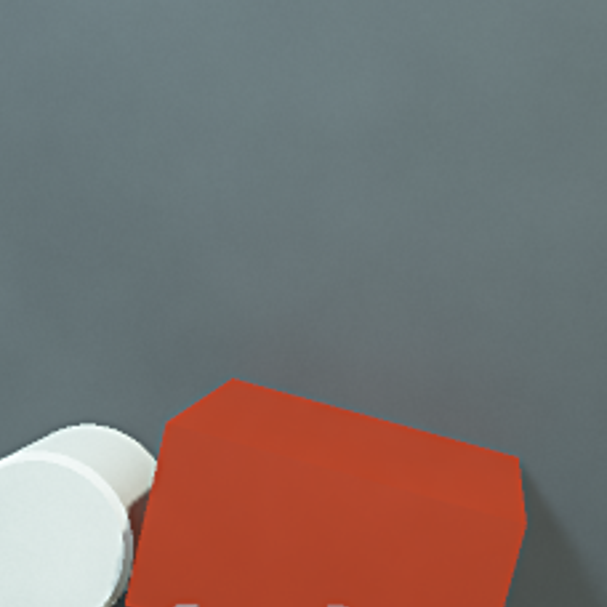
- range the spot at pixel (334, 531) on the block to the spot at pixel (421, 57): 0.1 metres
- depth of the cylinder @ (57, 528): 0.185 metres
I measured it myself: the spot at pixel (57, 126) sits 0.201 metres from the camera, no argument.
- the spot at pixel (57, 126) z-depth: 0.201 metres
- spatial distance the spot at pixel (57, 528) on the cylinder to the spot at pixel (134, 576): 0.028 metres
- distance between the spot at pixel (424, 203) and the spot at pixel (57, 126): 0.087 metres
